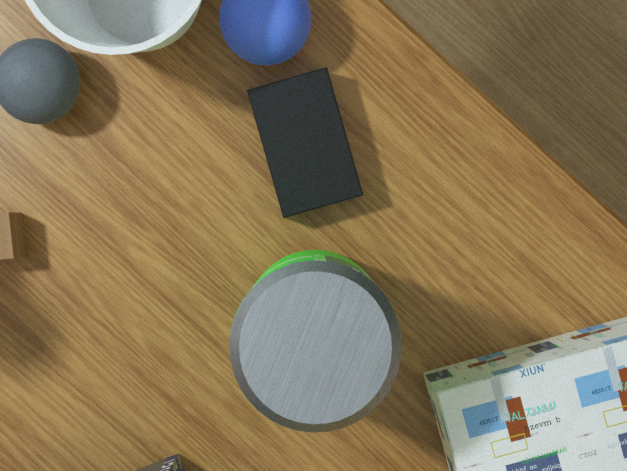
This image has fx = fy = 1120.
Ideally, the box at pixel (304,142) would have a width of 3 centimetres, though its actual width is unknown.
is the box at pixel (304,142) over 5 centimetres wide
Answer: Nope.
